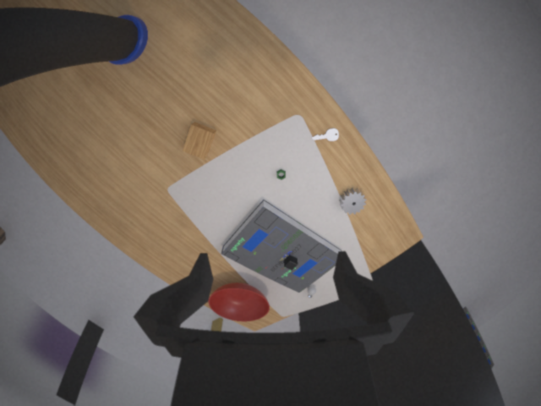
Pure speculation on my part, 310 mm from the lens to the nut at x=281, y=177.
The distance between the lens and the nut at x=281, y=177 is 424 mm.
